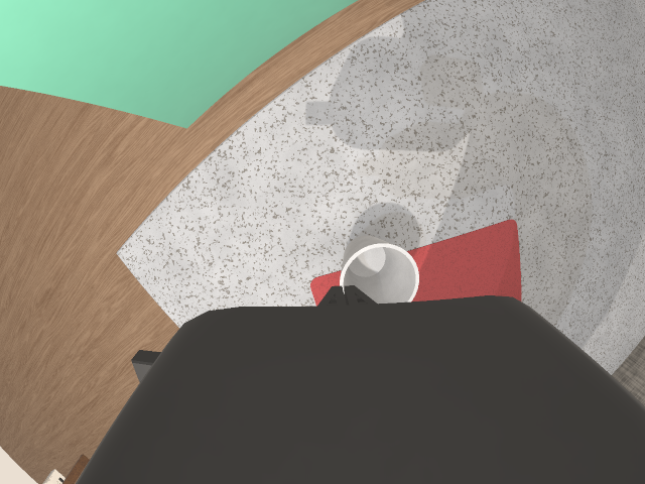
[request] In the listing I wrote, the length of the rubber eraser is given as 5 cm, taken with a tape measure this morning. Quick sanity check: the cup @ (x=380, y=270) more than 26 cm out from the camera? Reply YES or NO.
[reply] YES
